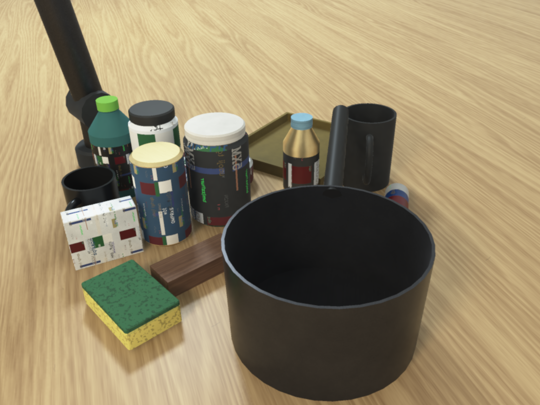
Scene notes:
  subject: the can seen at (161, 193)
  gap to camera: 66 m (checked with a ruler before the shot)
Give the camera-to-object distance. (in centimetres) It looks closer to 65.5 cm, so I'd double-check that 66 m.
